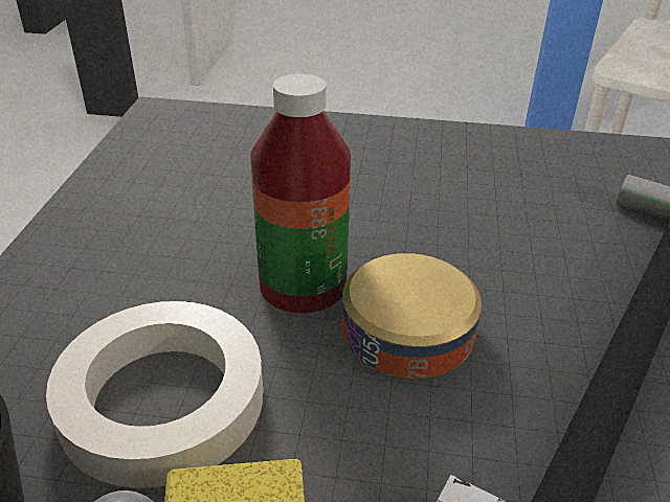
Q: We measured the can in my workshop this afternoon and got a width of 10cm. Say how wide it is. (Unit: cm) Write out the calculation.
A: Physical size ≈ 10.0 cm (your figure)
So the width is 10.0 cm.
